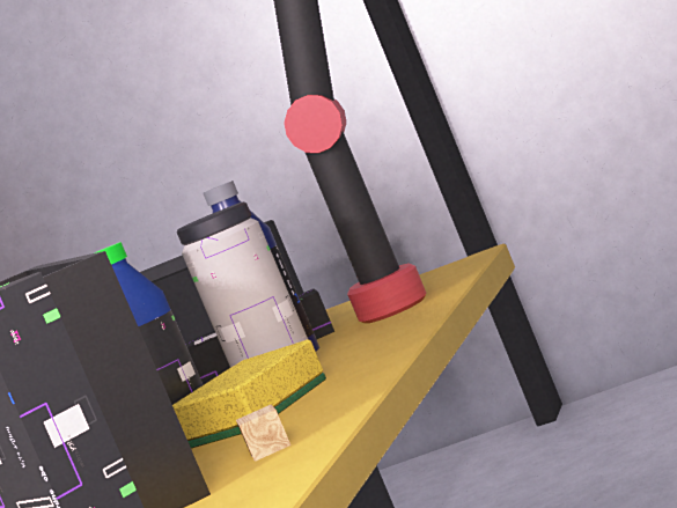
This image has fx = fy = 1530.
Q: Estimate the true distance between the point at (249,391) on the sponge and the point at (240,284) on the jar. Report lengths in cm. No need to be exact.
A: 15 cm
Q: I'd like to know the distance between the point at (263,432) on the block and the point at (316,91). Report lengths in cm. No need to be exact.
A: 47 cm
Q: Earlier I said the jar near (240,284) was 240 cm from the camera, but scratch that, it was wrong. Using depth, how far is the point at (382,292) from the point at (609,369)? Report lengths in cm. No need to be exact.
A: 267 cm
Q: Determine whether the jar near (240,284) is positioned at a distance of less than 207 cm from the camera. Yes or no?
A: yes
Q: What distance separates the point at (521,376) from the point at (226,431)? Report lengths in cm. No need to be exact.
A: 281 cm
